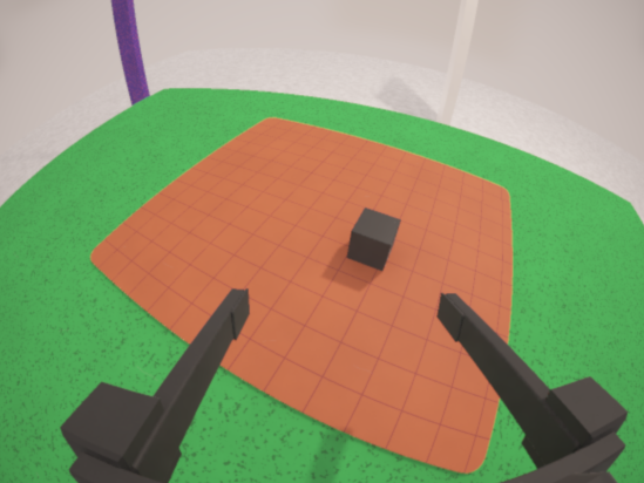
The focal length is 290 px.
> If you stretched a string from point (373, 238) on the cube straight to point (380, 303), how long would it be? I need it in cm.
4.3 centimeters
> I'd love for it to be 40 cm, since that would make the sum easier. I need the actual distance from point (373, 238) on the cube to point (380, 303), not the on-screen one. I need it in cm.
4.3 centimeters
